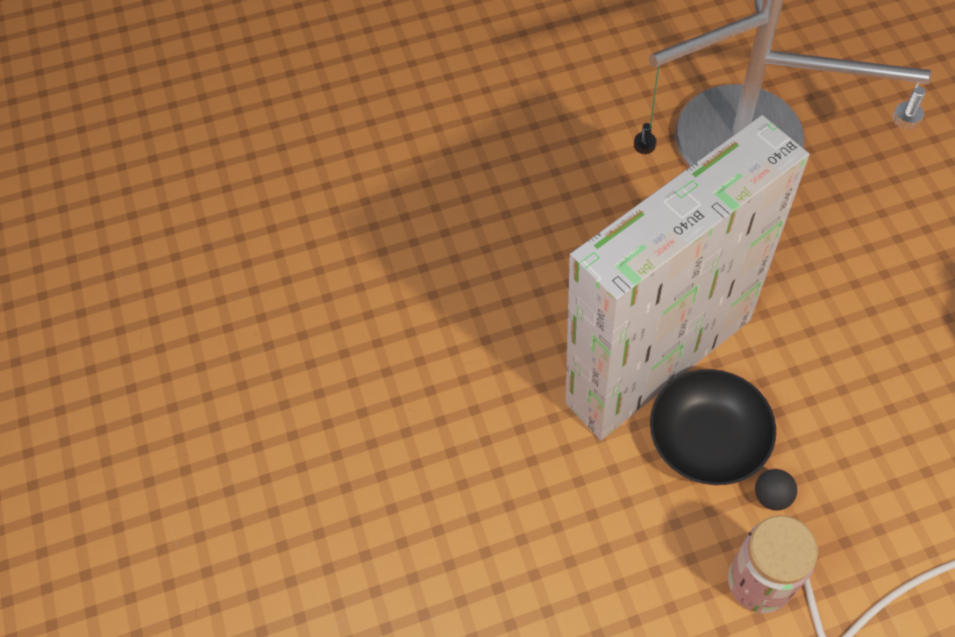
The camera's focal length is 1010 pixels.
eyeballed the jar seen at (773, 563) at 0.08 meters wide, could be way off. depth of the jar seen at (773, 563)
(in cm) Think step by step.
Actual span ≈ 5.9 cm
Endpoints: (741, 546), (804, 582)
Span in pixels = √((804 − 741)² + (582 − 546)²) = 73 px
Depth = focal length × actual span / span in pixels = 1010 × 5.9 / 73 = 81.6 cm
